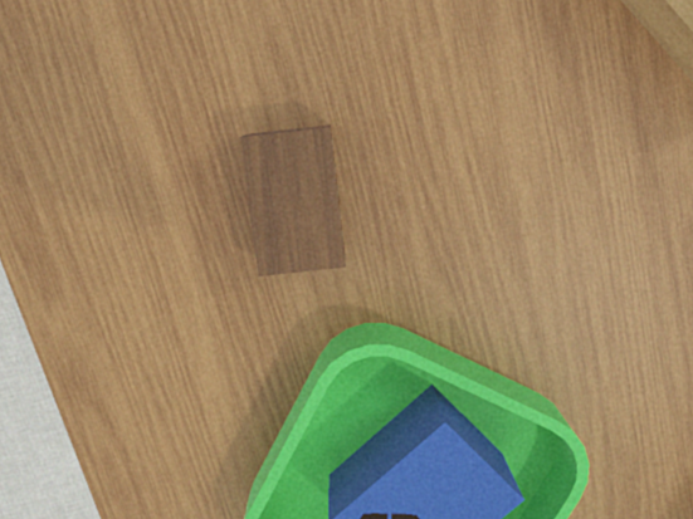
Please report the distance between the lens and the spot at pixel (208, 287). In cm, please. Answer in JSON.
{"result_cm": 28}
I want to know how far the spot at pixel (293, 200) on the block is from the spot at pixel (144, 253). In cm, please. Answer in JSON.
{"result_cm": 6.8}
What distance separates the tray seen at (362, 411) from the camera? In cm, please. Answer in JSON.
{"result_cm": 29}
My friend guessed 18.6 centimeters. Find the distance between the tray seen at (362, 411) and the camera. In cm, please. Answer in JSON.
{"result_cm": 29}
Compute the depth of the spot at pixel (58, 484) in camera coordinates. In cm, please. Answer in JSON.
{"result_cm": 101.8}
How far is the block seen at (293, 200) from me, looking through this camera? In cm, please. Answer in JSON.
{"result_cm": 25.1}
